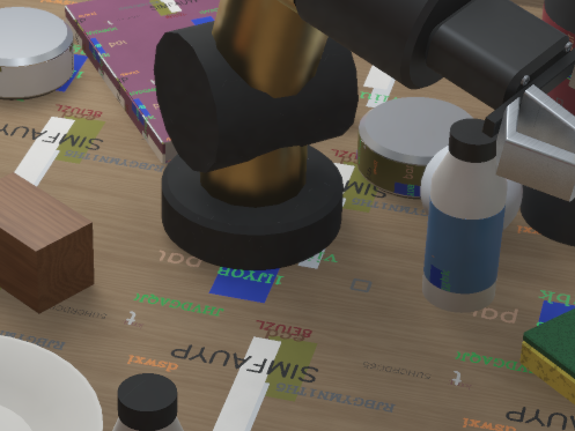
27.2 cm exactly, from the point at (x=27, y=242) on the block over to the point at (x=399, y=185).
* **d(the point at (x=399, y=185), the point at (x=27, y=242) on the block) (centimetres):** 27.2
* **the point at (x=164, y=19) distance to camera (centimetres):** 151.6
